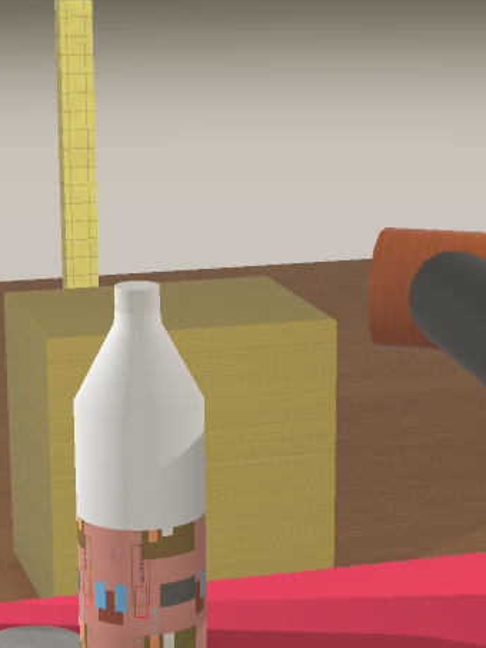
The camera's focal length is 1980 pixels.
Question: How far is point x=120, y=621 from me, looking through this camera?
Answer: 1.32 m

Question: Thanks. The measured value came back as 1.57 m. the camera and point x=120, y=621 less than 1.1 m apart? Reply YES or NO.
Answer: NO

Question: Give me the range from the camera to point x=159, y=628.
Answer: 1.57 m

